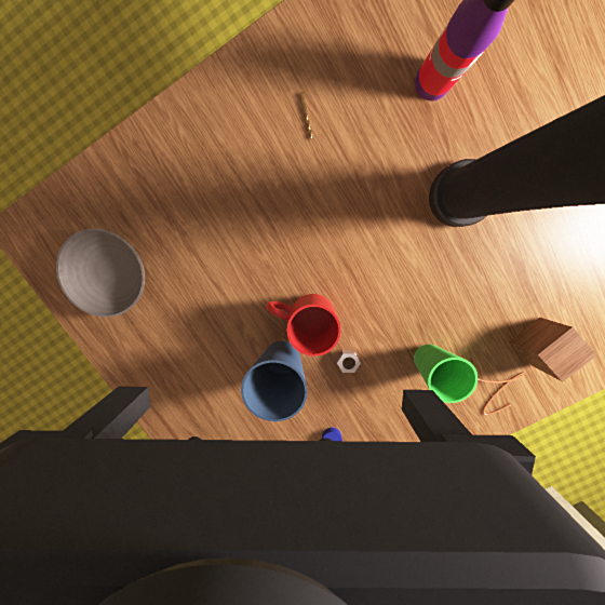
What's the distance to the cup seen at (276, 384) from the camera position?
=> 442mm
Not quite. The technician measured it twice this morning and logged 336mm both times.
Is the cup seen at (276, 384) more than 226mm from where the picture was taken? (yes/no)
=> yes
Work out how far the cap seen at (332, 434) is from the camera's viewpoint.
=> 364mm
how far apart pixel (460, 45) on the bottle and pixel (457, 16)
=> 18mm
